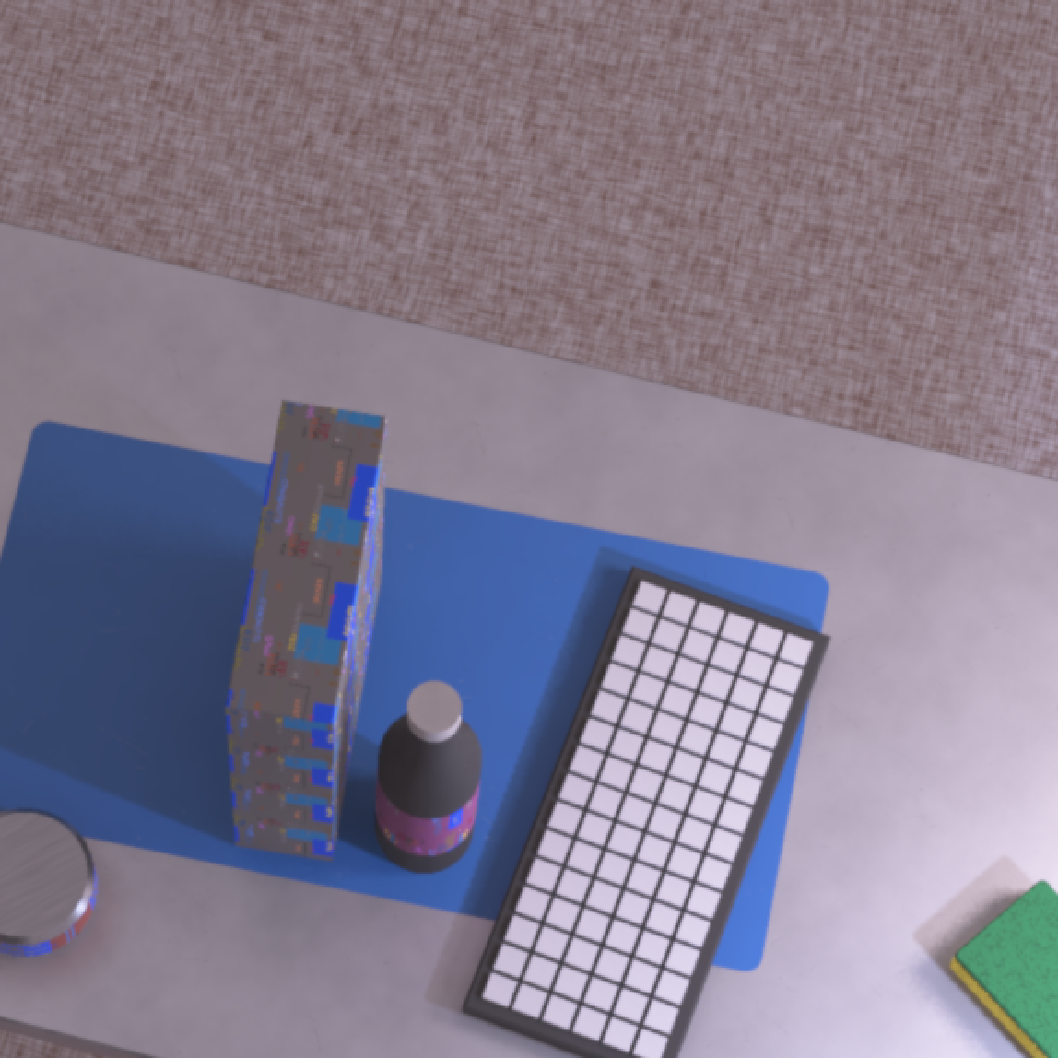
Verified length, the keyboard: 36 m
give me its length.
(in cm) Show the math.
36 m can't be right, so I'll go by the picture.
Depth ≈ 239.8 cm
Opposite edges: (563, 1050), (731, 601)
Size in the image = √((731 - 563)² + (1050 - 601)²) = 479 px
Focal length ≈ 3970 px
Physical size = depth × size in the image / focal length = 239.8 × 479 / 3970 = 28.9 cm
